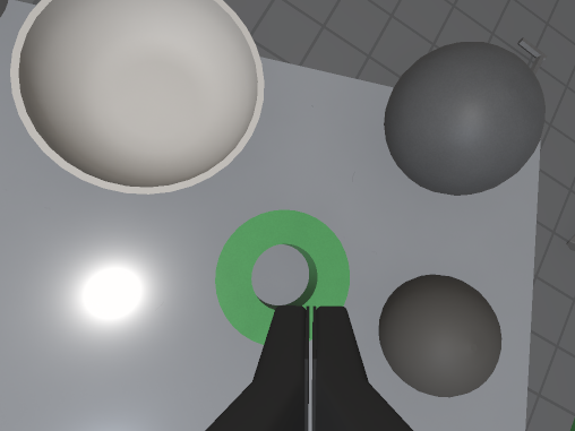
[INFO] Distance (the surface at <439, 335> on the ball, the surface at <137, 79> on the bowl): 18.7 centimeters
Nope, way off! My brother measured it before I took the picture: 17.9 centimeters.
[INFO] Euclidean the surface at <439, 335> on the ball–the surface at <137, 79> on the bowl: 17.9 centimeters
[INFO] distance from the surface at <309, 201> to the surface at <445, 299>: 8.1 centimeters
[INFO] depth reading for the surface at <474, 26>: 22.6 centimeters
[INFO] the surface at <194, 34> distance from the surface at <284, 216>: 9.9 centimeters
